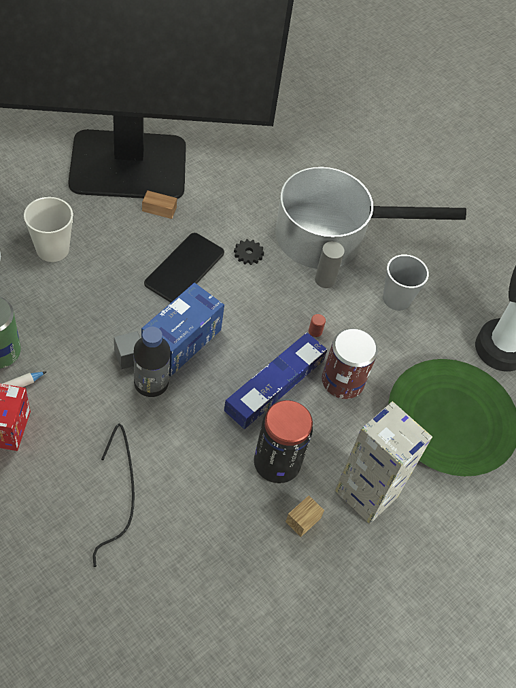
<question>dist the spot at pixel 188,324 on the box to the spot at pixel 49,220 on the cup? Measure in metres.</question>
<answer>Roughly 0.35 m.</answer>
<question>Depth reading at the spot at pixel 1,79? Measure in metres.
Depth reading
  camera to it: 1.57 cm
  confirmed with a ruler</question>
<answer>1.57 cm can't be right. It looks like about 1.57 m.</answer>
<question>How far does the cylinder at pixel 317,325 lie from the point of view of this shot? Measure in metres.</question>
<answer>Depth: 1.55 m.</answer>
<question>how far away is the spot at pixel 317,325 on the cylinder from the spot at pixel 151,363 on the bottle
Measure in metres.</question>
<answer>They're about 0.31 m apart.</answer>
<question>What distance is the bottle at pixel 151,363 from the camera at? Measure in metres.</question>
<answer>1.39 m, roughly.</answer>
